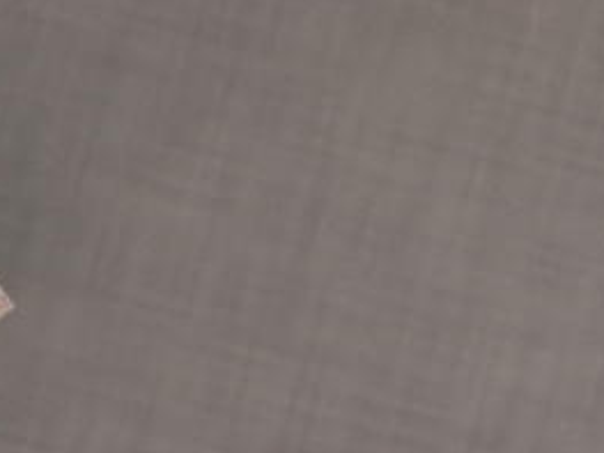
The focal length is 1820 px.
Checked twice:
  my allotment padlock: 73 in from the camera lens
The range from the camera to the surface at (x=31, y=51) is 21 in.
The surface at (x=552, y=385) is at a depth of 21 in.
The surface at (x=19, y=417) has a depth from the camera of 21 in.
